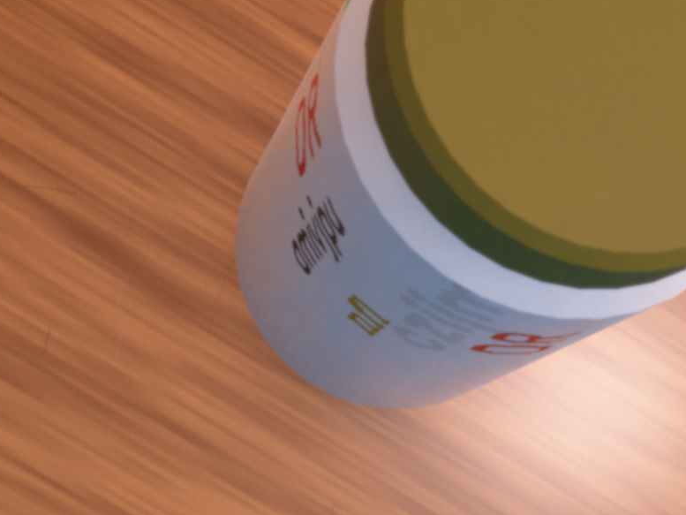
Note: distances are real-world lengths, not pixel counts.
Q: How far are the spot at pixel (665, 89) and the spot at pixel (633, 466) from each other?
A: about 0.14 meters
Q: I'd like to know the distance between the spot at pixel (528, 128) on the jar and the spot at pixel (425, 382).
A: about 0.086 meters
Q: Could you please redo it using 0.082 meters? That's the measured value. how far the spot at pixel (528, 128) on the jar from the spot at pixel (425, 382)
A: 0.082 meters
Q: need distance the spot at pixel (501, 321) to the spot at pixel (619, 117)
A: about 0.034 meters
